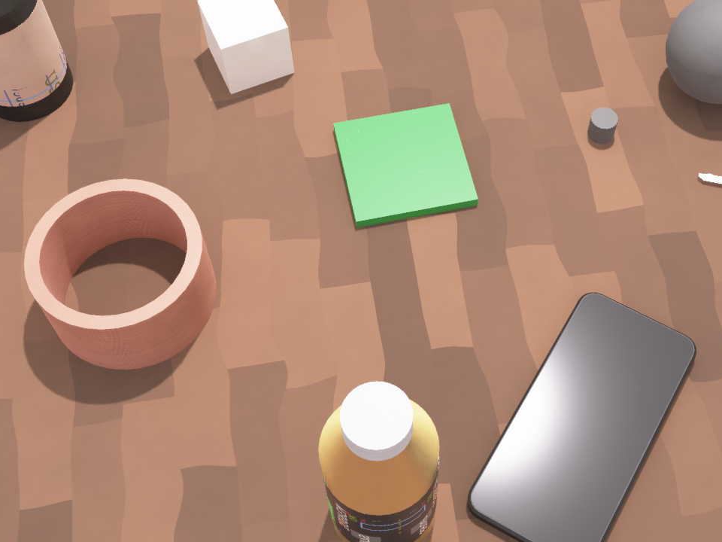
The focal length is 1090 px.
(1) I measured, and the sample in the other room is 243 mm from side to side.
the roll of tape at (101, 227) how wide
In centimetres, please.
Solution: The width of the roll of tape at (101, 227) is 8.7 cm.
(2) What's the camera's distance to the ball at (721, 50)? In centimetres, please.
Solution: The ball at (721, 50) has a depth from the camera of 63.5 cm.
